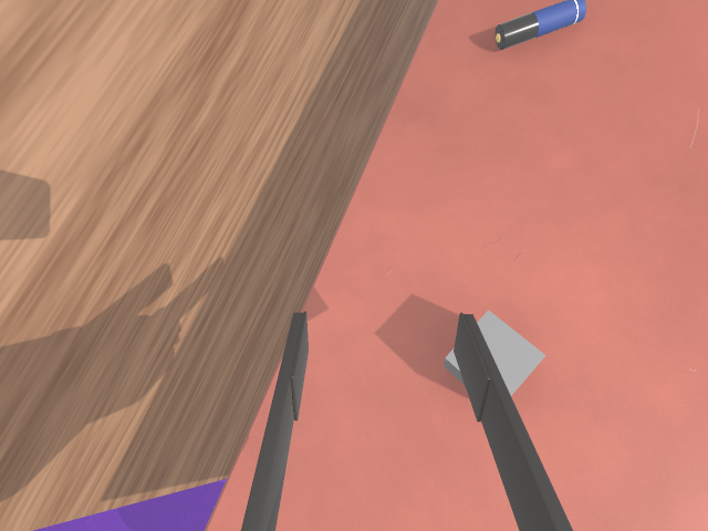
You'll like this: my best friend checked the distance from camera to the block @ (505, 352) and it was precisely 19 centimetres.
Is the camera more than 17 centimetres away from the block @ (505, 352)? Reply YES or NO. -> YES
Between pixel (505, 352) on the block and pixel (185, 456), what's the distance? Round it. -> 40 centimetres
